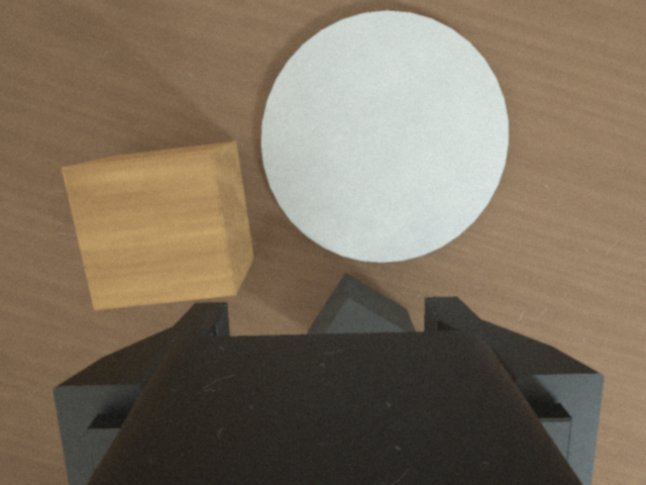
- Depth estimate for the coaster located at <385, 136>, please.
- The coaster located at <385, 136> sits 22.4 cm from the camera.
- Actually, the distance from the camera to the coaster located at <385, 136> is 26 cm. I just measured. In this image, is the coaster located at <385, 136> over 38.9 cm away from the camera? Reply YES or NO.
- NO
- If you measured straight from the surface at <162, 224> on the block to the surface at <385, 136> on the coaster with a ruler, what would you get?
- From the surface at <162, 224> on the block to the surface at <385, 136> on the coaster it is 11.3 cm.
